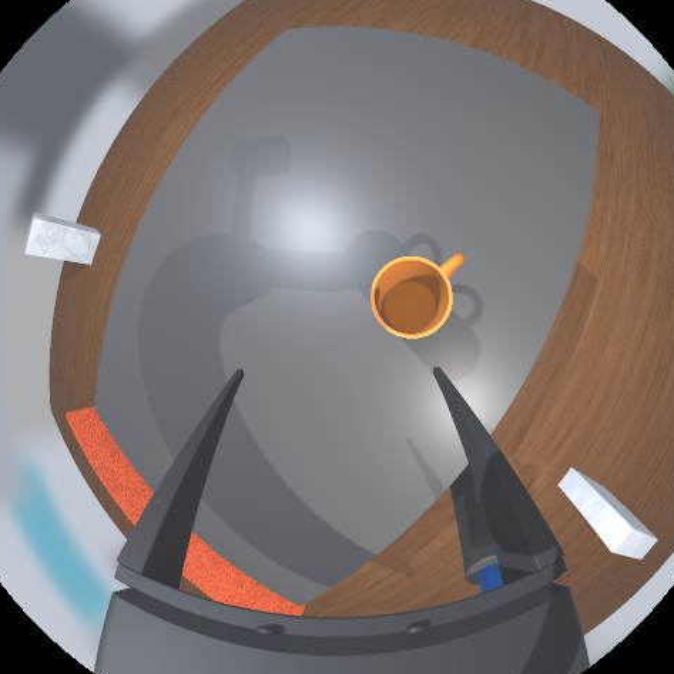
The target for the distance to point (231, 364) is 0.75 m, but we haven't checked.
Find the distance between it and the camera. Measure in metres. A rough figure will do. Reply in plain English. The depth of point (231, 364) is 0.38 m.
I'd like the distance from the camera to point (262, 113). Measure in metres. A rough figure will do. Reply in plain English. In camera coordinates, point (262, 113) has a depth of 0.36 m.
